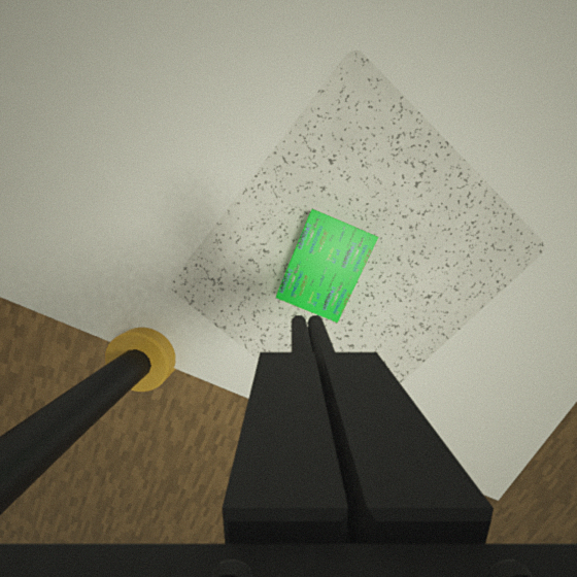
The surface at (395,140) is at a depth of 28 centimeters.
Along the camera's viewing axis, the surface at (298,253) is 28 centimeters out.
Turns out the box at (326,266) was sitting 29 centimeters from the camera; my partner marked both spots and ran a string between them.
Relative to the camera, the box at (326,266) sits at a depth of 29 centimeters.
